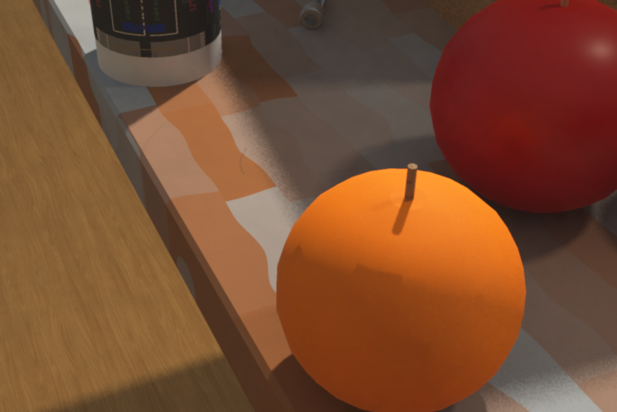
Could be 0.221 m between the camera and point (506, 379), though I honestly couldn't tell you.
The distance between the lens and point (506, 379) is 0.268 m.
